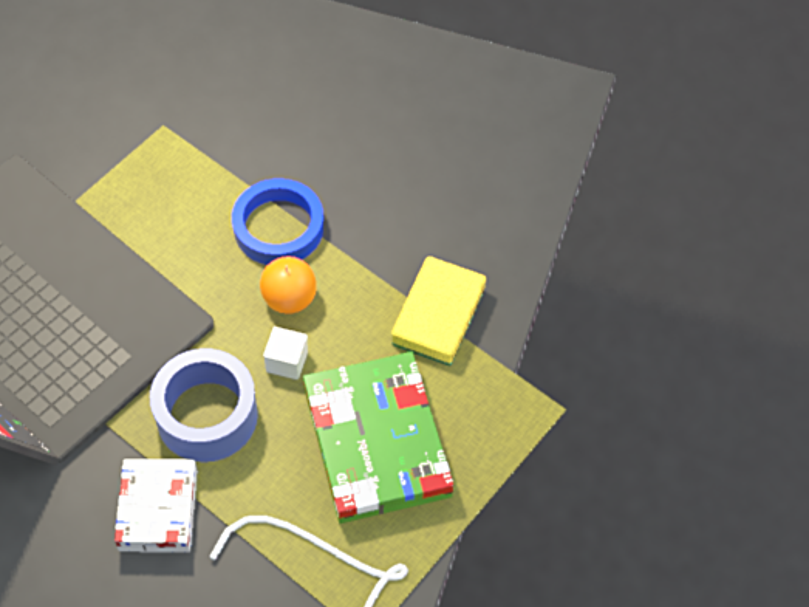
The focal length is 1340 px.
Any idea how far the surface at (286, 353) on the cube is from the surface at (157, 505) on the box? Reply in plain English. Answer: ~0.2 meters
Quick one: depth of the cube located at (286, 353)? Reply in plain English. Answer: Close to 1.37 meters.
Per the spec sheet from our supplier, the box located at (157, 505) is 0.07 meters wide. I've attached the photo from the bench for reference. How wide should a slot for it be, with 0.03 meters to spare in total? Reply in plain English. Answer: That would be 0.1 meters.
